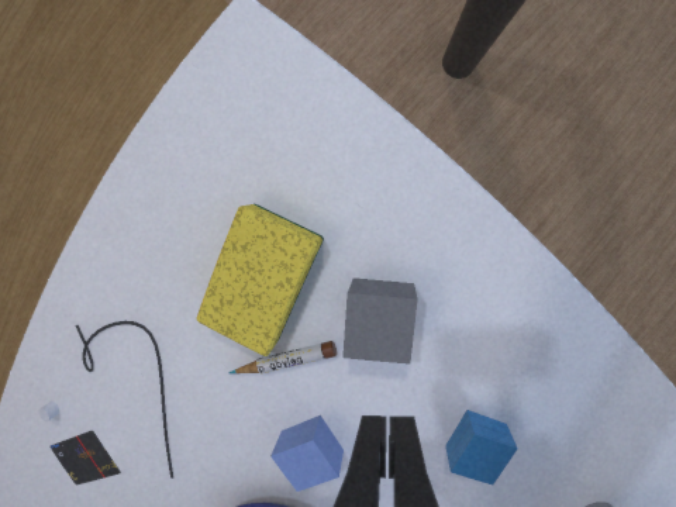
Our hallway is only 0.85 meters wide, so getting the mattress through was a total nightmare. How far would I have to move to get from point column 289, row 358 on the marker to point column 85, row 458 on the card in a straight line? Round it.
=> about 0.28 meters
